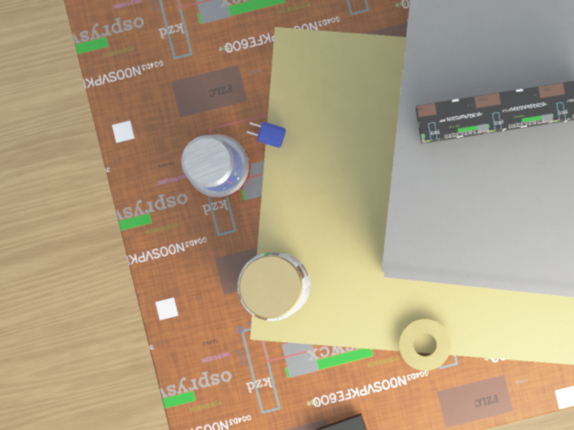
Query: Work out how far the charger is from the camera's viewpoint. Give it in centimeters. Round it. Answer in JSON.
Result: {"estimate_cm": 189}
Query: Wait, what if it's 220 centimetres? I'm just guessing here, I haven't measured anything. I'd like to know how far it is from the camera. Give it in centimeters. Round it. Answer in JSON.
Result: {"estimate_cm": 189}
